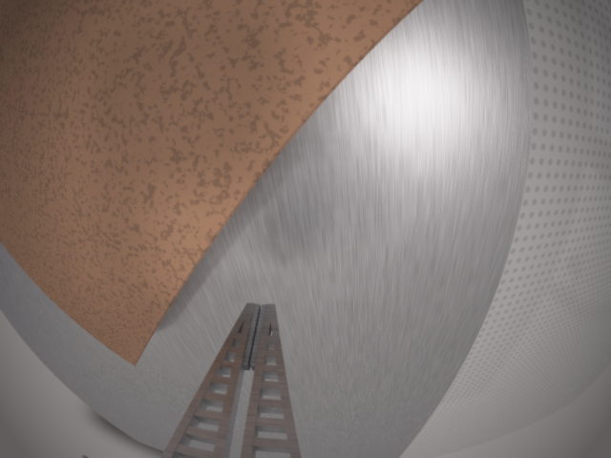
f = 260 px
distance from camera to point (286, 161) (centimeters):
10.5
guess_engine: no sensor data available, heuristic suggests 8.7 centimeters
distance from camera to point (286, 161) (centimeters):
10.5
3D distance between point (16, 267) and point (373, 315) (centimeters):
37.7
